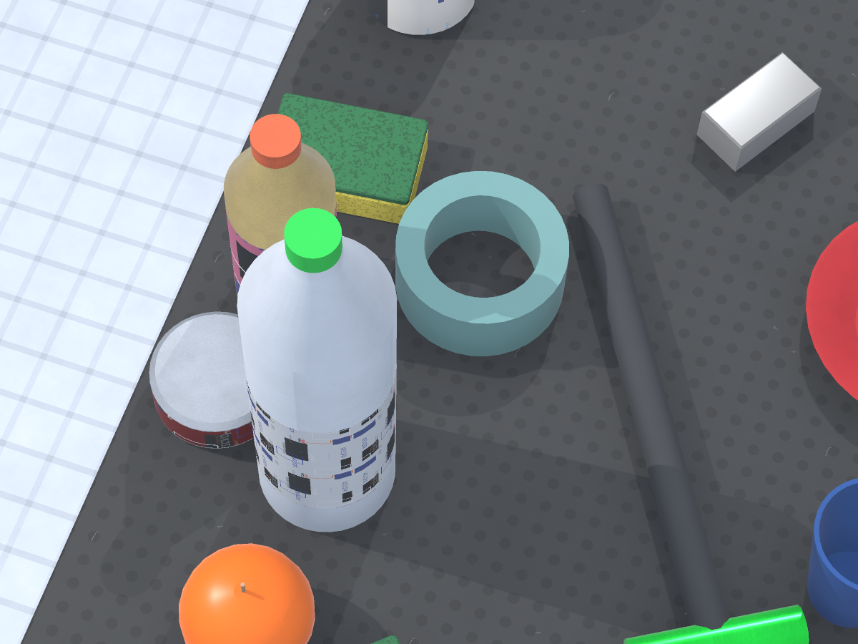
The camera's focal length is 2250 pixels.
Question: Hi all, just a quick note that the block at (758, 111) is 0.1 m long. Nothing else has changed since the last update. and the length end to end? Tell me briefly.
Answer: 0.1 m, going by the figure you gave.

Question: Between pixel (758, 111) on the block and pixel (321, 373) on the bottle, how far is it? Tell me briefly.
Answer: Straight line: 0.55 m.

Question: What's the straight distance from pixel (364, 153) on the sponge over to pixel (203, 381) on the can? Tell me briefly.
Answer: Straight line: 0.24 m.

